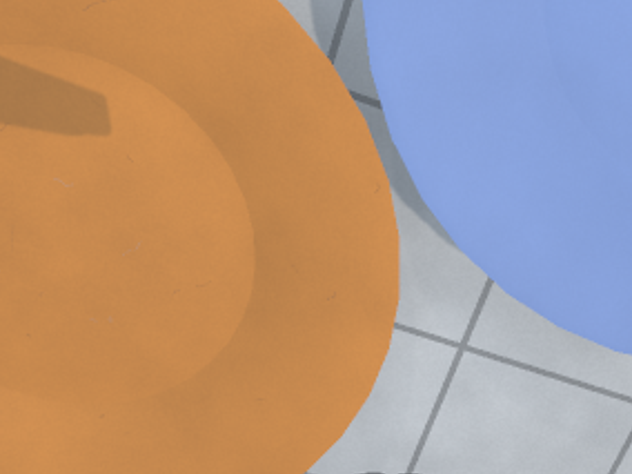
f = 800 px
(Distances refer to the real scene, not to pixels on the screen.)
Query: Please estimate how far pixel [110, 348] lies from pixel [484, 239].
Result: 106 mm
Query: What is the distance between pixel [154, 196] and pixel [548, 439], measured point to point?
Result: 125 mm
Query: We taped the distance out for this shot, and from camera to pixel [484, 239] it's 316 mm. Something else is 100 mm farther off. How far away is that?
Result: 416 mm
